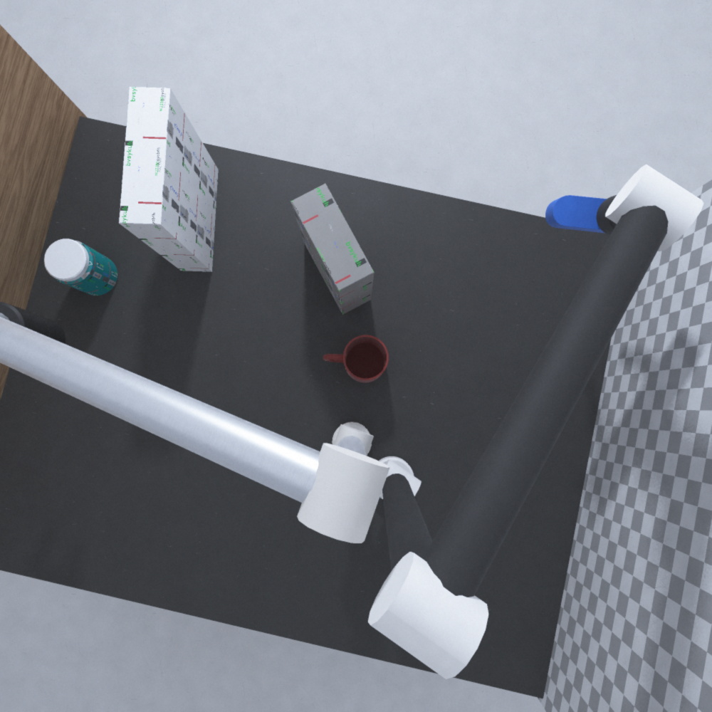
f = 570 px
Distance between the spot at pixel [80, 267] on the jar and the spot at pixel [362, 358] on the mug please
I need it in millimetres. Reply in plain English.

The Euclidean distance from the spot at pixel [80, 267] on the jar to the spot at pixel [362, 358] on the mug measures 505mm.

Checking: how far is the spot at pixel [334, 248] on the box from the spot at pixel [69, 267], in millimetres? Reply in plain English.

Measured in 3D, the distance from the spot at pixel [334, 248] on the box to the spot at pixel [69, 267] is 454mm.

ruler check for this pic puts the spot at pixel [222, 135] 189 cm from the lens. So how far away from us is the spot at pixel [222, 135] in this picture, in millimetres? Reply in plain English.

Seen from the camera, the spot at pixel [222, 135] lies at a depth of 1890mm.

